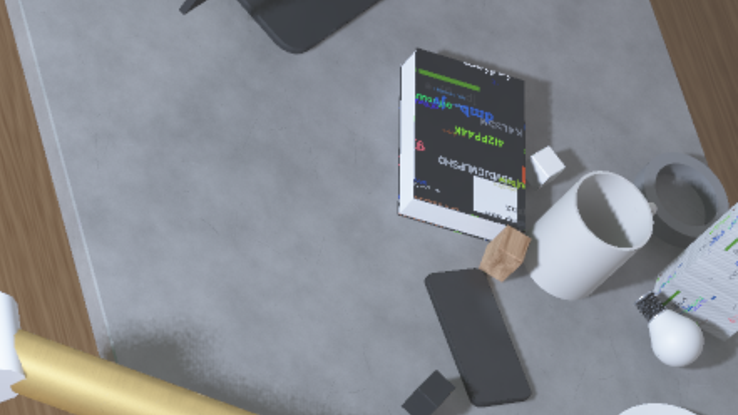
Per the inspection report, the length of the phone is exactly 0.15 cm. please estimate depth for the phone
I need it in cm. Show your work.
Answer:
0.15 cm can't be right, so I'll go by the picture.
Physical span ~ 14.6 cm
Edge pixels: (452, 272), (503, 403)
Span in pixels = sqrt((503 - 452)**2 + (403 - 272)**2) = 141 px
Focal length ~ 3420 px
Depth = focal length * physical span / span in pixels = 3420 * 14.6 / 141 = 354.1 cm
